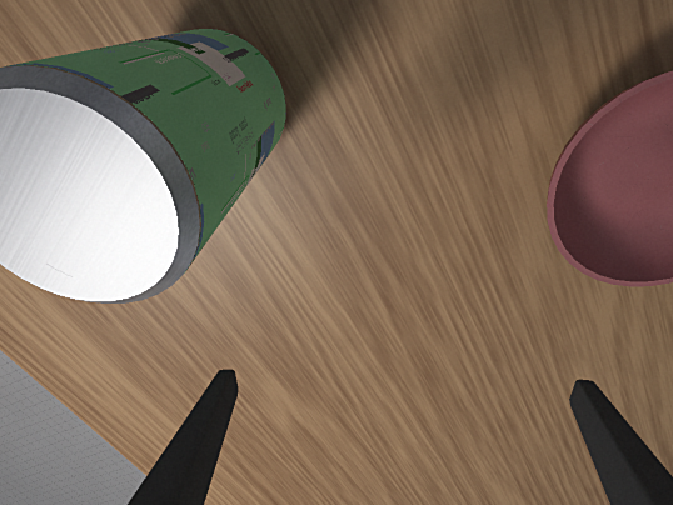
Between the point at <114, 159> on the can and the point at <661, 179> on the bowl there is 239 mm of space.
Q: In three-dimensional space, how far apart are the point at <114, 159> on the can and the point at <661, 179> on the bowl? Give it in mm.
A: 239 mm.
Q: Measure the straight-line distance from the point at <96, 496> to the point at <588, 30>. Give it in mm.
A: 1993 mm.
